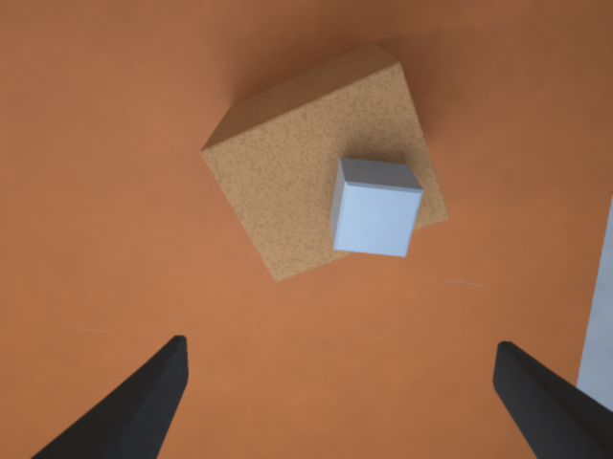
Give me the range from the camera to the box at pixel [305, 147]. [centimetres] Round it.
20 centimetres
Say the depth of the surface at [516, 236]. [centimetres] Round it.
33 centimetres
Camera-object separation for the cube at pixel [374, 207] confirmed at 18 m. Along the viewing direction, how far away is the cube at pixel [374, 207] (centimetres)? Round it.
I think there's been a mix-up: it looks like 18 centimetres, not 18 m.
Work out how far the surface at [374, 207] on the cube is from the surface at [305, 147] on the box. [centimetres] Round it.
5 centimetres
